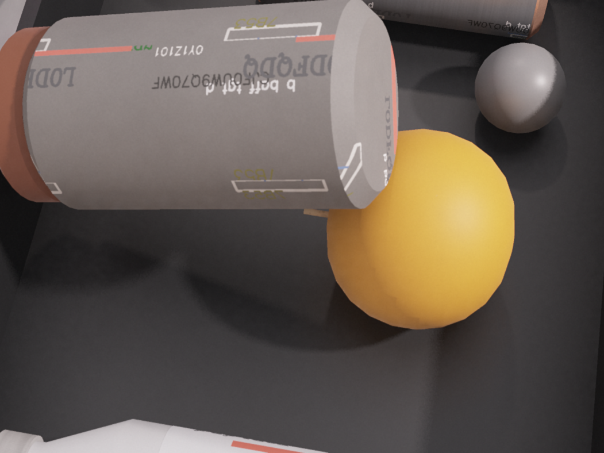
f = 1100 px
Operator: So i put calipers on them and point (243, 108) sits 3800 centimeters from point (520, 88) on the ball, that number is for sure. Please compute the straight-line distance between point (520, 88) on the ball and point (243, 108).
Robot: 3800 centimeters can't be right. It looks like about 15.8 centimeters.
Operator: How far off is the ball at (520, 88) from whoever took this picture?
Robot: Approximately 46.9 centimeters
